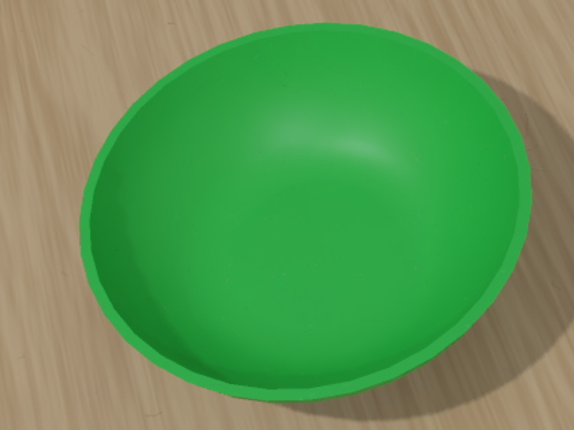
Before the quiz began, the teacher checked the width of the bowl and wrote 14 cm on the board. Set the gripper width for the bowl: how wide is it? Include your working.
Physical size ≈ 14.0 cm (from the question)
There's nothing to calculate: the width is 14.0 cm.
